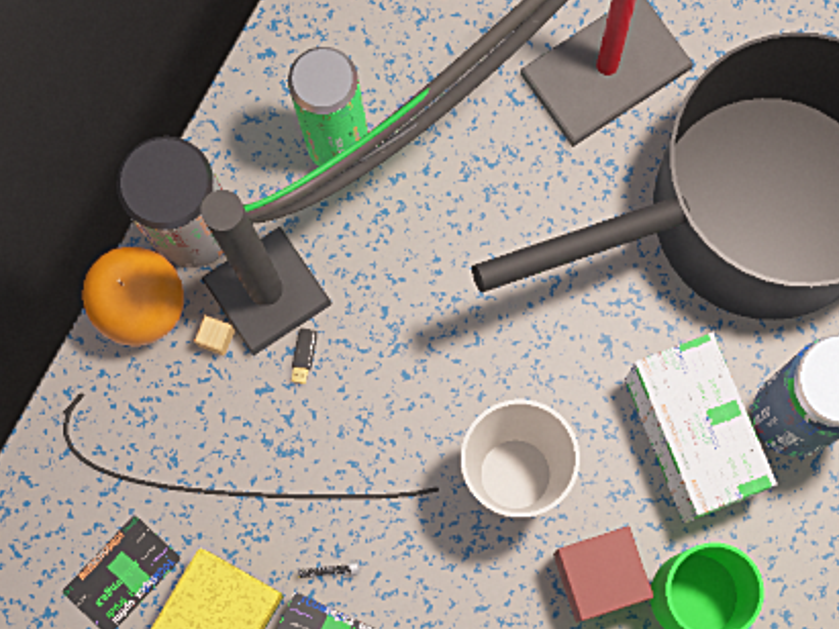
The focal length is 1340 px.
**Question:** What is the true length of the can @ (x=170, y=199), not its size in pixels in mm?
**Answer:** 114 mm.

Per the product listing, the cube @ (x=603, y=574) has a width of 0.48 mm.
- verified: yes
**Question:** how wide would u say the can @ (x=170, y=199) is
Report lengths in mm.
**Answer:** It measures about 71 mm.

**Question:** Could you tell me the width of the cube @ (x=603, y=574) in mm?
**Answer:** It looks closer to 61 mm, so I'd double-check that 0.48 mm.

